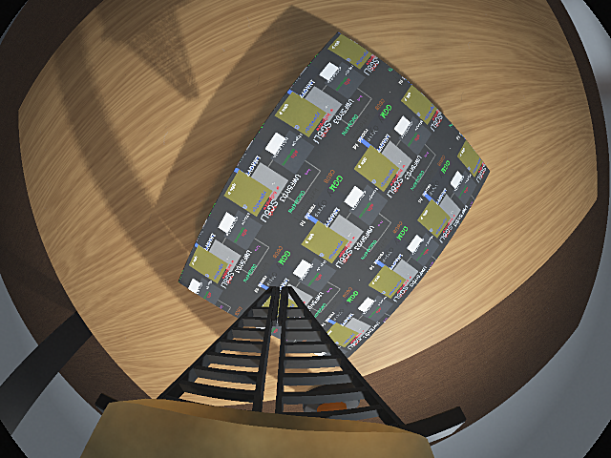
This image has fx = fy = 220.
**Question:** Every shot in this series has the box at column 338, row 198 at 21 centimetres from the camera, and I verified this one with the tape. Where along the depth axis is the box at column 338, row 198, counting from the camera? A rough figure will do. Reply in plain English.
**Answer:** 21 centimetres.

